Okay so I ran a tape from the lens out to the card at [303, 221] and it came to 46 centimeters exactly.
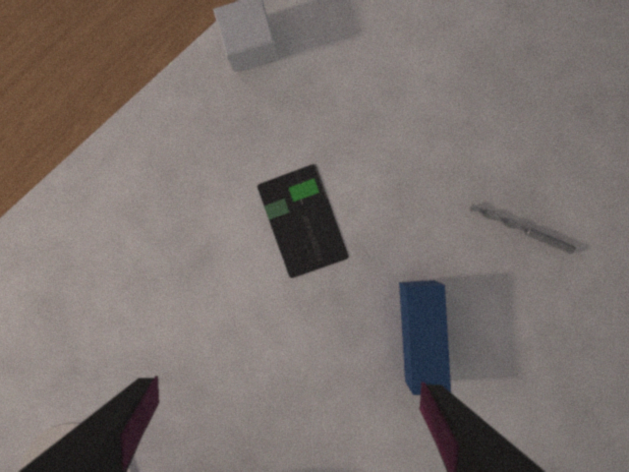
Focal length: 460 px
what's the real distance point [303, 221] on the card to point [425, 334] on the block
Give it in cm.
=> 16
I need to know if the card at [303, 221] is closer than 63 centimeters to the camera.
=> yes
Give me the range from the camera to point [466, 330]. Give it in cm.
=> 46
